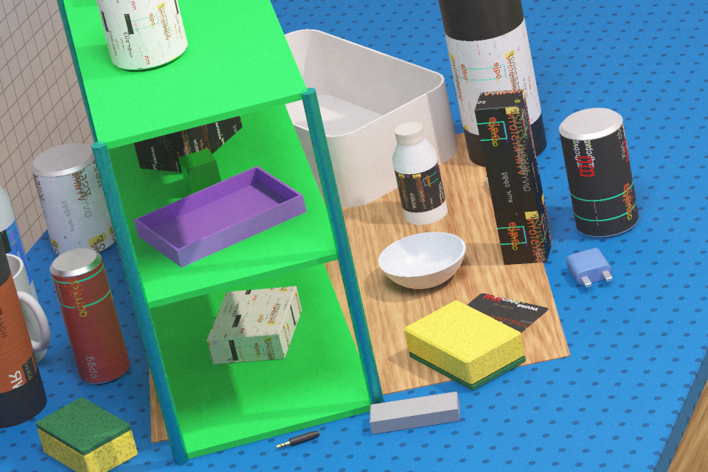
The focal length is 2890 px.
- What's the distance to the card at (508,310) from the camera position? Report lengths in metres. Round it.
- Approximately 2.9 m.
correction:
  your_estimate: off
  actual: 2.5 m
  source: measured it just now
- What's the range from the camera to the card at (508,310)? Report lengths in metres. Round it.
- 2.5 m.
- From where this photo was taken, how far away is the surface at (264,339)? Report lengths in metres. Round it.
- Approximately 2.5 m.
